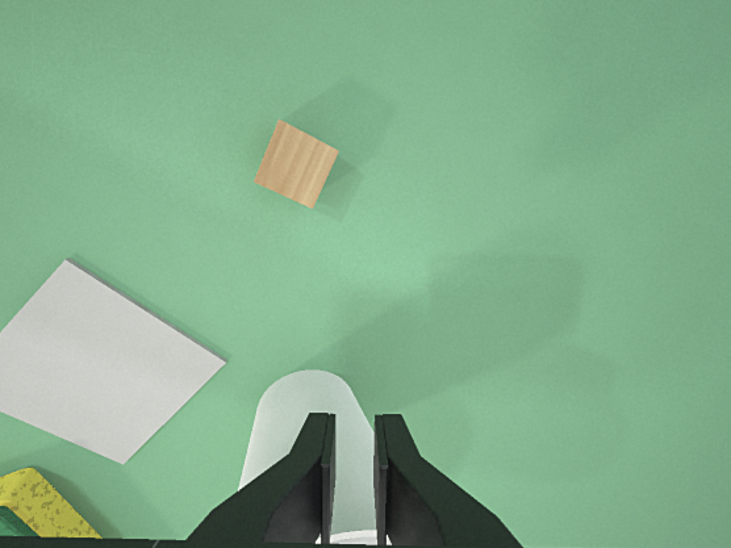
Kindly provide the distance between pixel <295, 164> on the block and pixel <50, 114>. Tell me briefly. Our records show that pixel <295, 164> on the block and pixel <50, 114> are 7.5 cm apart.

Based on your figure, 7.5 cm.

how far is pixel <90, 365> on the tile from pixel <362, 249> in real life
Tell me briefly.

I get 11.4 cm.

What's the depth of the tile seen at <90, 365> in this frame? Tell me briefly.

12.9 cm from the camera.

